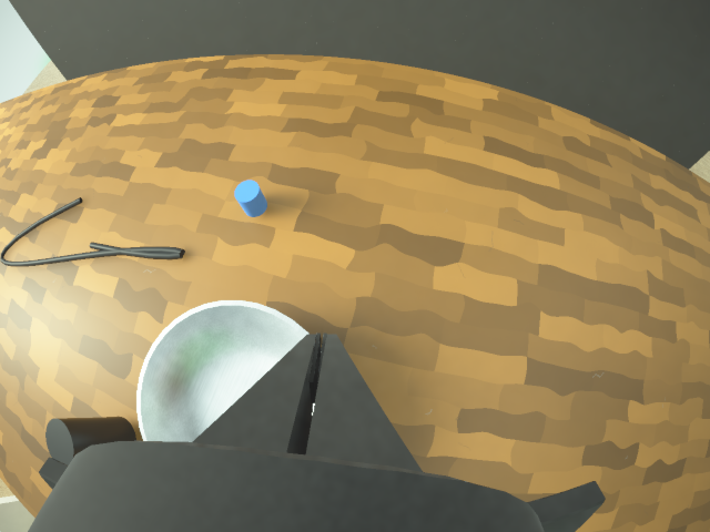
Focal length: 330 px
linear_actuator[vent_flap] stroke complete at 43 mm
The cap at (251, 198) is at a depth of 213 mm.
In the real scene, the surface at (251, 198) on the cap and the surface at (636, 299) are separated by 312 mm, point to point.
